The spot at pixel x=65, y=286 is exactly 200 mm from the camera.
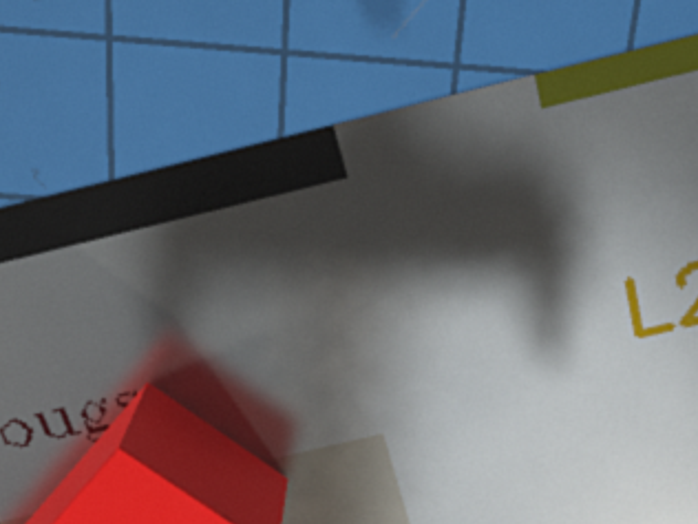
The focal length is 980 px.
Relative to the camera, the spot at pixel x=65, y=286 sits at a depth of 200 mm.
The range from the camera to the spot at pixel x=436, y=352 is 203 mm.
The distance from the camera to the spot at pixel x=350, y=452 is 213 mm.
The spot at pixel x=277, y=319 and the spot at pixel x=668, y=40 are 94 mm apart.
